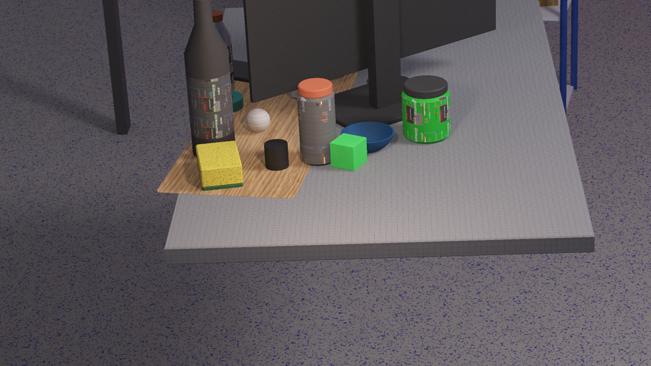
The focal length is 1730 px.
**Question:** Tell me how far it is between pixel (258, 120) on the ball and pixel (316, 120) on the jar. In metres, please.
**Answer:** That's roughly 0.2 meters.

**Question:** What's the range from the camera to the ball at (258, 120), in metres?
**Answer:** The camera is 3.1 meters from the ball at (258, 120).

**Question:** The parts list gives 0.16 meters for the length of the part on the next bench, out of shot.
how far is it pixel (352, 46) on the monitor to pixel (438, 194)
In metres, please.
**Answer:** 0.4 meters or so.

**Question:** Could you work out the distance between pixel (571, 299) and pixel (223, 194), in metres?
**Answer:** My estimate is 1.4 meters.

